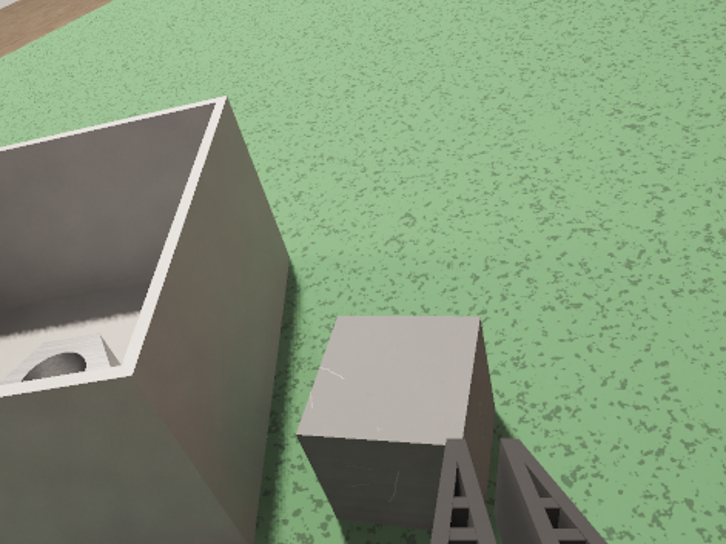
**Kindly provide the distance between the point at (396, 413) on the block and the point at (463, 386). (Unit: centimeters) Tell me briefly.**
Looks like 1.7 cm.

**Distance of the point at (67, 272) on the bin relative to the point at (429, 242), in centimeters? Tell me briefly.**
Close to 15.5 cm.

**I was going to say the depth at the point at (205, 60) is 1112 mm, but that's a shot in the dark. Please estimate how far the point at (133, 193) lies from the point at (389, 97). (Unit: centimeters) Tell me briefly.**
17 cm or so.

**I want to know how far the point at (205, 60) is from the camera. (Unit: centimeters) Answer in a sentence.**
Its depth is about 49 cm.

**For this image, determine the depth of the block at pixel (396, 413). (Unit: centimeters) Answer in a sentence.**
It's roughly 16 cm from the lens.

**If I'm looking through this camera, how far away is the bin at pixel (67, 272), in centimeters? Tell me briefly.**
Somewhere near 28.5 cm.

